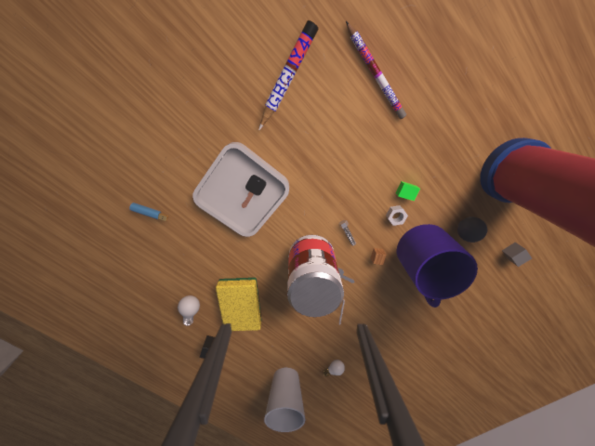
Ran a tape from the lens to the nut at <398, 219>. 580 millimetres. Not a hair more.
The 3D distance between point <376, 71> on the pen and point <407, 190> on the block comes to 225 millimetres.
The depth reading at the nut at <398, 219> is 580 millimetres.
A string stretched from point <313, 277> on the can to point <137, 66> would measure 465 millimetres.
